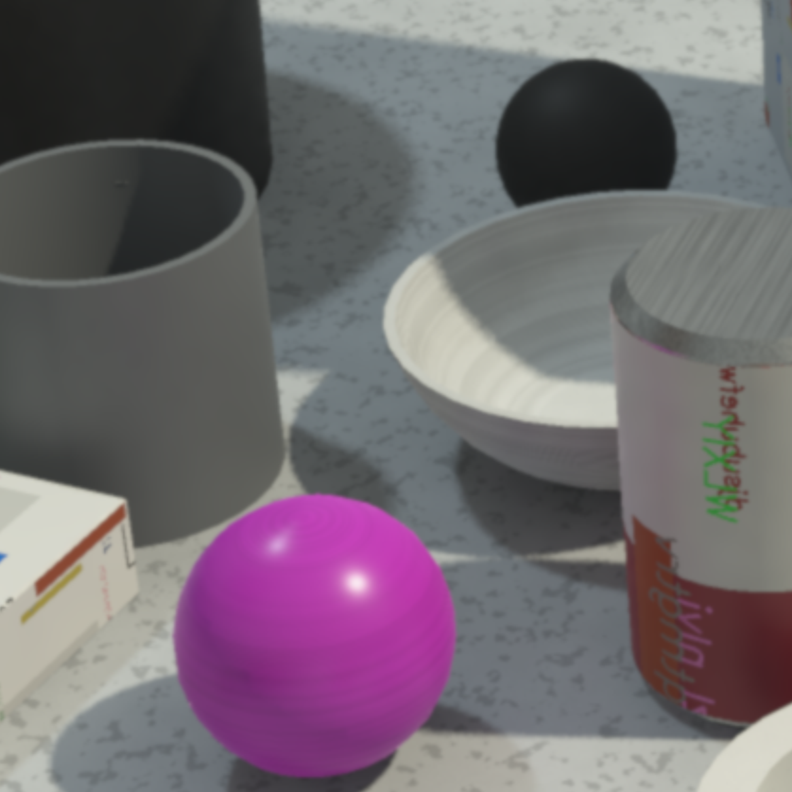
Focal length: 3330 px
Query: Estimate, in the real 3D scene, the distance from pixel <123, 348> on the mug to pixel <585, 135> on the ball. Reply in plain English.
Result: Measured point to point, pixel <123, 348> on the mug and pixel <585, 135> on the ball are 189mm apart.
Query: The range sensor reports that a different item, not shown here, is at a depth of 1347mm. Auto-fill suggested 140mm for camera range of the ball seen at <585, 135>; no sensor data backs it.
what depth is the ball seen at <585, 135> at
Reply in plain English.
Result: In camera coordinates, the ball seen at <585, 135> has a depth of 1008mm.
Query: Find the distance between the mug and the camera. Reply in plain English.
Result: The z-distance from the camera to the mug is 864mm.
